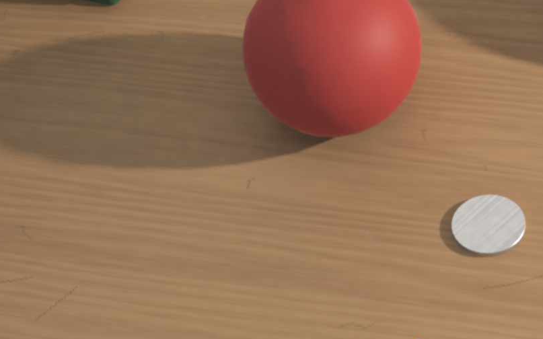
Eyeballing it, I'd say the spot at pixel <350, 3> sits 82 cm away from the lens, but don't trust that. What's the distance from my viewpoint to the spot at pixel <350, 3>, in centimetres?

~59.2 cm.

